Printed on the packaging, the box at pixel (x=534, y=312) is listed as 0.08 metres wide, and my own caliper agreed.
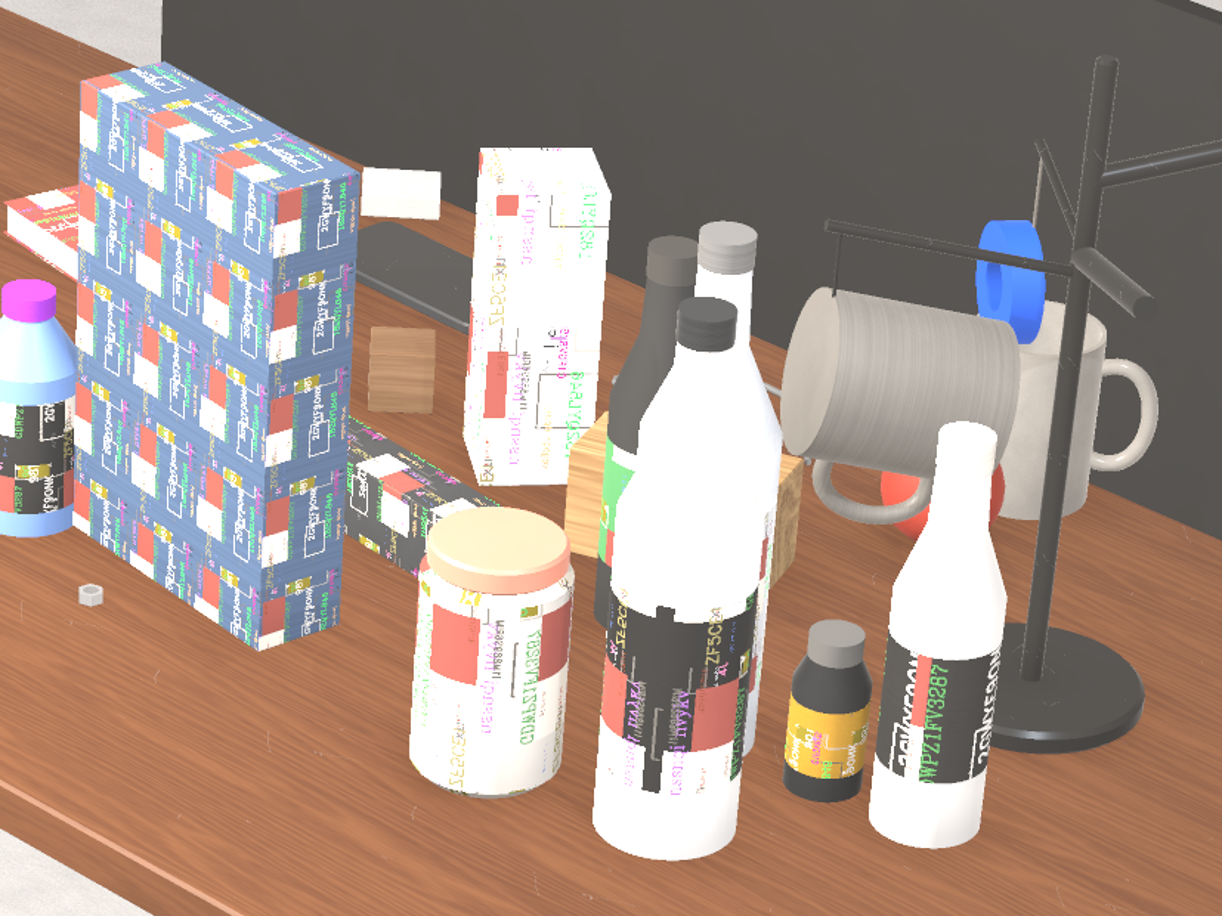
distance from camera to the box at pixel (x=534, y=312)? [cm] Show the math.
Physical size = 8.0 cm, as given
Edges: (470, 313), (600, 320)
Size in pixels = sqrt((600 - 470)^2 + (320 - 313)^2) = 130 px
Focal length ≈ 4750 px
Depth = focal length * physical size / size in pixels = 4750 * 8.0 / 130 = 292.3 cm
